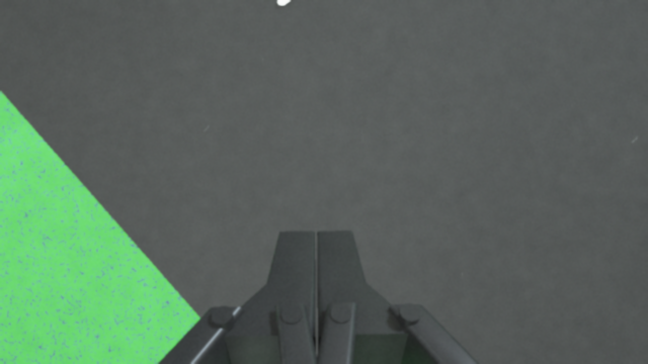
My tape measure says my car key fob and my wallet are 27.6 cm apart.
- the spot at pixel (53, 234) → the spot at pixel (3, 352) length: 39.8 cm.
